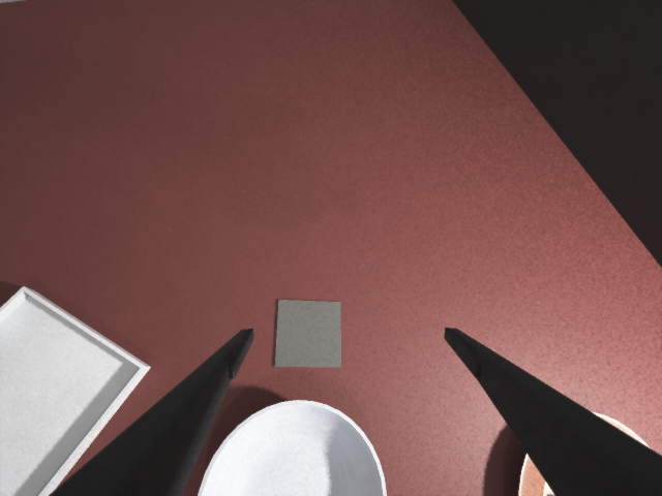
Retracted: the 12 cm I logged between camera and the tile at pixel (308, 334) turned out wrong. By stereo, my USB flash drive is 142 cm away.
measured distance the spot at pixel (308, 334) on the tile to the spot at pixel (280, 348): 3 cm.
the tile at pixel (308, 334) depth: 33 cm.
